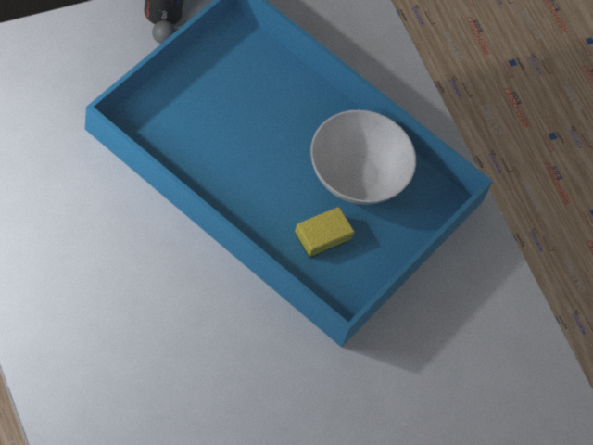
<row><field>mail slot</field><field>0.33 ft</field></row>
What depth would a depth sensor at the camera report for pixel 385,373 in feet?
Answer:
9 ft
